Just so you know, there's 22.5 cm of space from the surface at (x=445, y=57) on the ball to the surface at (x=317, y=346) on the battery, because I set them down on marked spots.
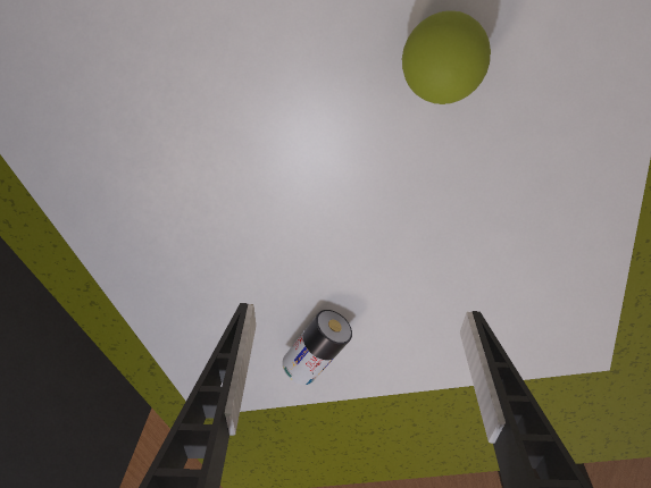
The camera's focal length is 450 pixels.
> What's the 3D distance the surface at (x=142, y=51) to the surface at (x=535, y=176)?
about 24.5 cm
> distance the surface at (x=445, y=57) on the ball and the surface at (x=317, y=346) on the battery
22.5 cm
